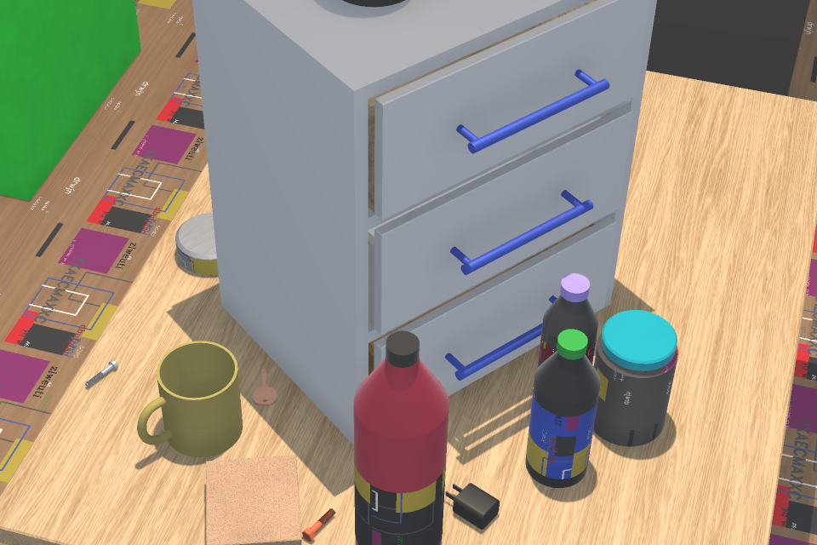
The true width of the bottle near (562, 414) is 0.07 m.
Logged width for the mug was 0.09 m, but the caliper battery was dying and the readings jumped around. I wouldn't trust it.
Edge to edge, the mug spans 0.1 m.
